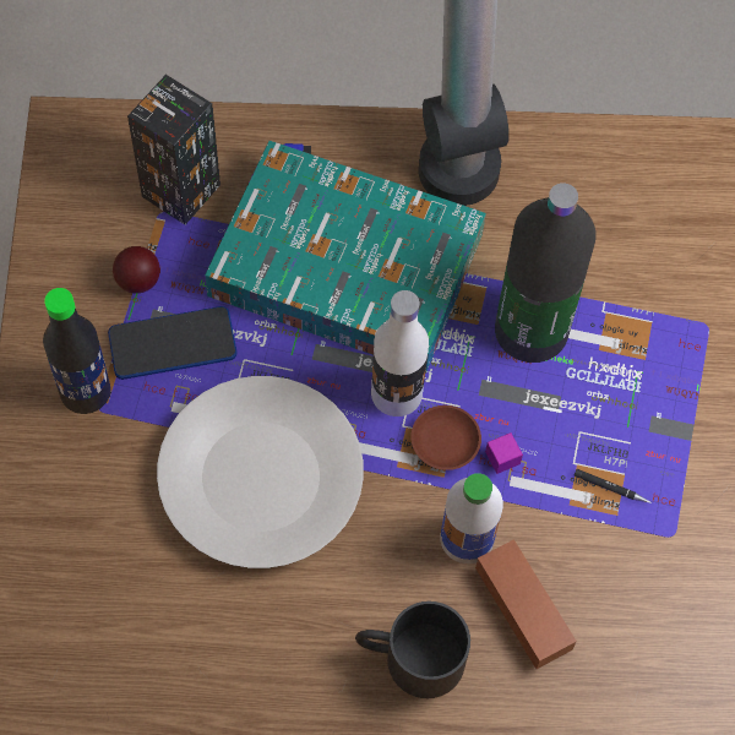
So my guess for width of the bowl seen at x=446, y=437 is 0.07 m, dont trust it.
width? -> 0.08 m
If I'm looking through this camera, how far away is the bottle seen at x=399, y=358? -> 1.94 m
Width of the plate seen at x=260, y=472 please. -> 0.23 m
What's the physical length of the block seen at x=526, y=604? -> 0.14 m
